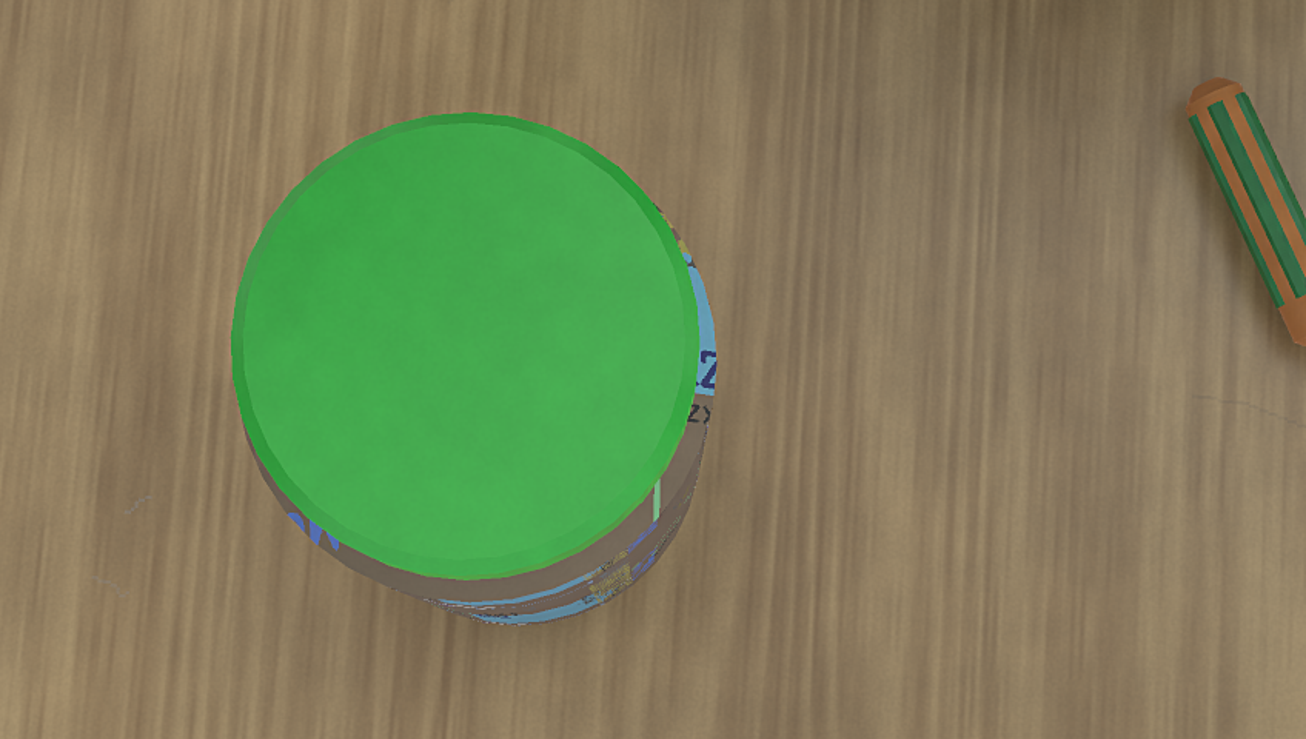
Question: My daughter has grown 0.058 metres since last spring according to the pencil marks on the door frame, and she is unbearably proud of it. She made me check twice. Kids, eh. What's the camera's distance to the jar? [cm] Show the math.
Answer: Actual size ≈ 6.8 cm
Edges: (238, 295), (707, 429)
Size in pixels = √((707 − 238)² + (429 − 295)²) = 488 px
Focal length ≈ 2220 px
Depth = focal length × actual size ÷ size in pixels = 2220 × 6.8 ÷ 488 = 30.9 cm
